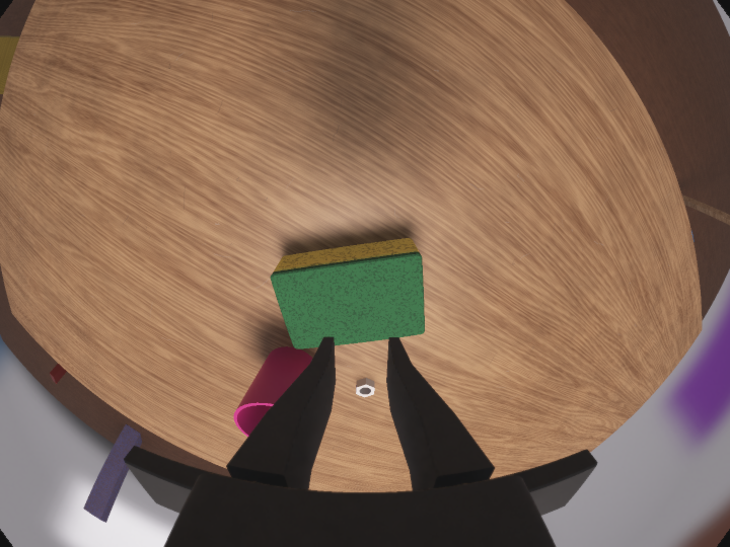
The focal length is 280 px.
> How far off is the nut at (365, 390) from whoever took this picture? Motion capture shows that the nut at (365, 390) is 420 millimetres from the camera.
420 millimetres.
